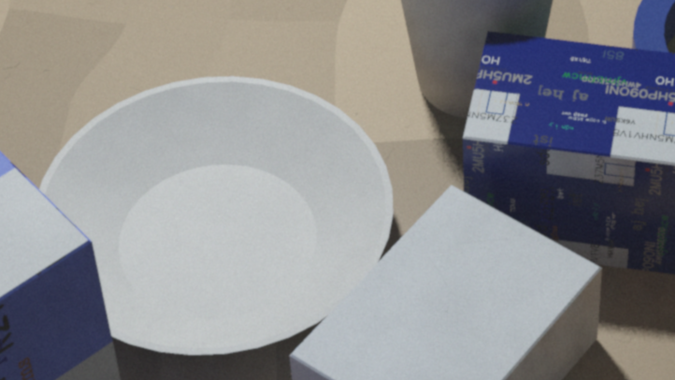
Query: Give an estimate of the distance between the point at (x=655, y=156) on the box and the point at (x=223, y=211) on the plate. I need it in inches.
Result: Straight-line distance, the point at (x=655, y=156) on the box to the point at (x=223, y=211) on the plate: 7.4 inches.
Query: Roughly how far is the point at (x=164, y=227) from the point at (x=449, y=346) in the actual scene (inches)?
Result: The direct distance between the point at (x=164, y=227) and the point at (x=449, y=346) works out to 6.1 inches.
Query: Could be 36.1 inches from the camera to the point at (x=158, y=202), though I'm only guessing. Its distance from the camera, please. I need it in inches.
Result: The point at (x=158, y=202) sits 37.5 inches from the camera.
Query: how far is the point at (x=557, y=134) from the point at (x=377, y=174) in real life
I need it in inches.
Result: The point at (x=377, y=174) and the point at (x=557, y=134) are 3.4 inches apart.
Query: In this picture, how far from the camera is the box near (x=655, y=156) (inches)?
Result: The distance between the lens and the box near (x=655, y=156) is 34.3 inches.
